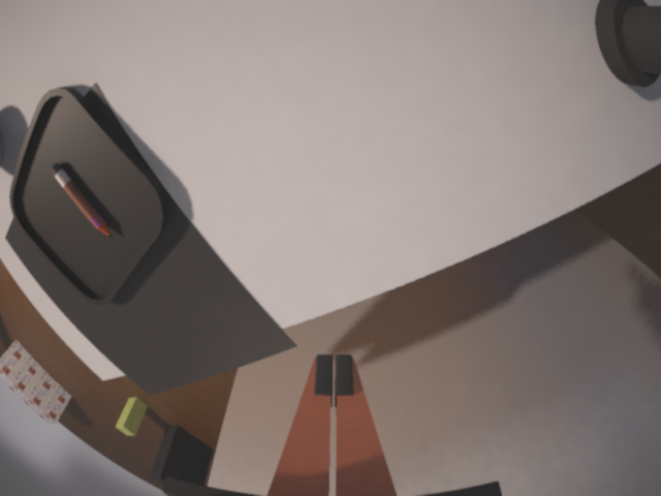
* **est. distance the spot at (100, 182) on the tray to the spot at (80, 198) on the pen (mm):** 28
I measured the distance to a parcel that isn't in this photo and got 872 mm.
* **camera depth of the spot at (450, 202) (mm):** 230
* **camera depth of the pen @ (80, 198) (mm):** 215
